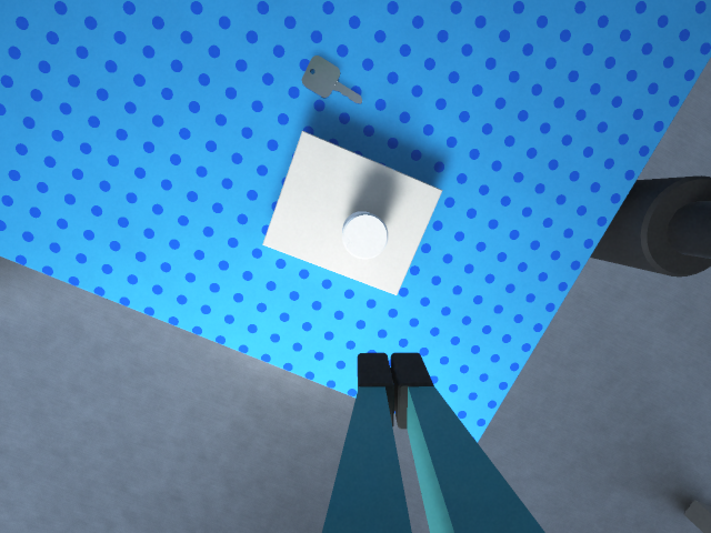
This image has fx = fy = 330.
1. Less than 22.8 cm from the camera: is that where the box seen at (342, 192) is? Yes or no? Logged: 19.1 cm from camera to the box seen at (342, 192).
yes
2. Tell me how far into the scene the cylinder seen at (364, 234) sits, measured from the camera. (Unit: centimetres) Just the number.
16.7
